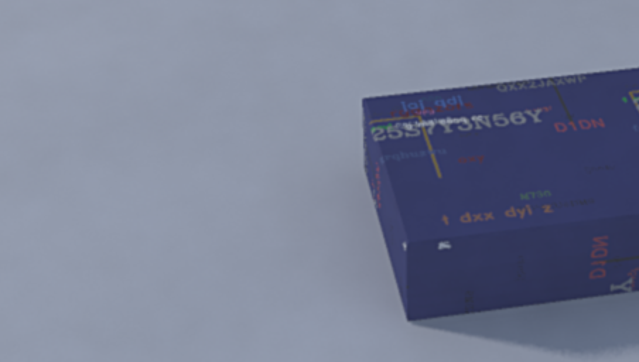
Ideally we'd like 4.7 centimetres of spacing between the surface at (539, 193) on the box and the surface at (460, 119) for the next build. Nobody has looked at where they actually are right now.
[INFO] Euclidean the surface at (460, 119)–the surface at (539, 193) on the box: 4 centimetres.
